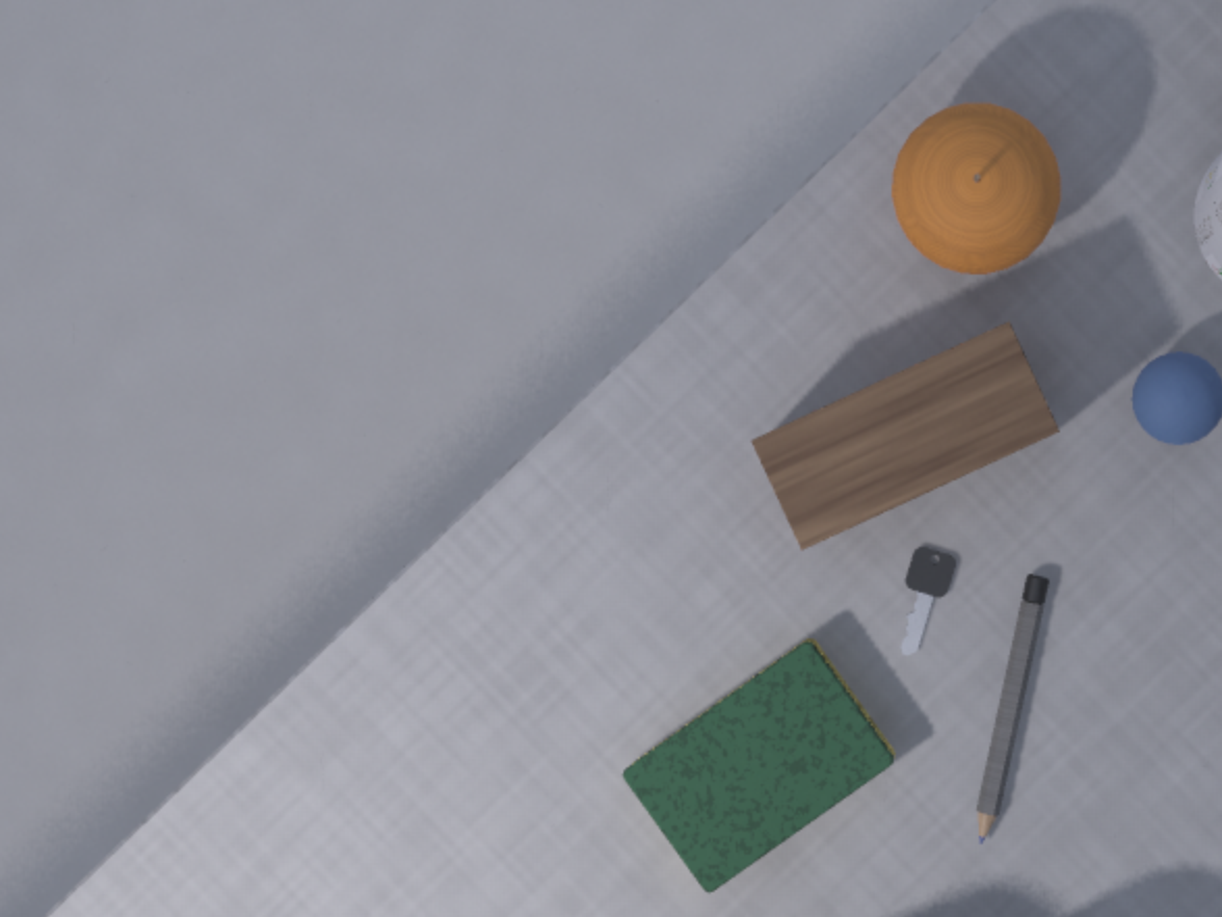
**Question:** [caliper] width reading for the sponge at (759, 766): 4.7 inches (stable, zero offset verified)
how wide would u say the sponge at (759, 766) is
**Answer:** 4.7 inches.

